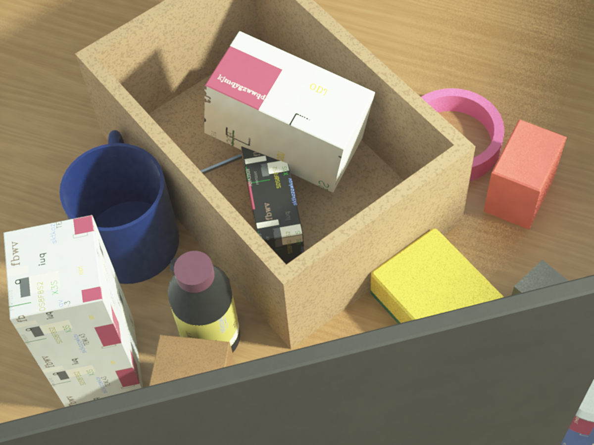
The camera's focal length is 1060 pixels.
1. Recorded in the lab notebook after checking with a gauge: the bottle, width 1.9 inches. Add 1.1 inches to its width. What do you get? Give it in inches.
3
